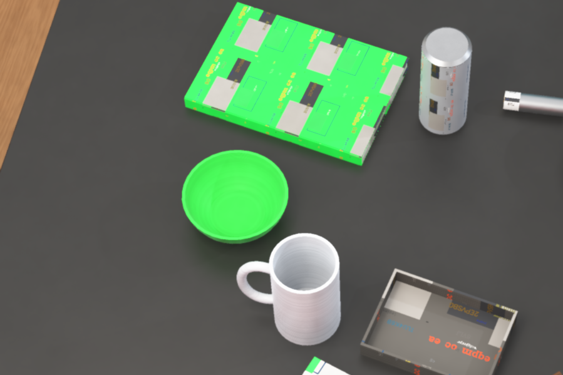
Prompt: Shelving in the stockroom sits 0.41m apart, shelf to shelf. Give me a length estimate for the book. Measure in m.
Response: around 0.22m

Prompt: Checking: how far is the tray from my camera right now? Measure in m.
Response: around 1.82m

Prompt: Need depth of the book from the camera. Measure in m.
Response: around 1.96m

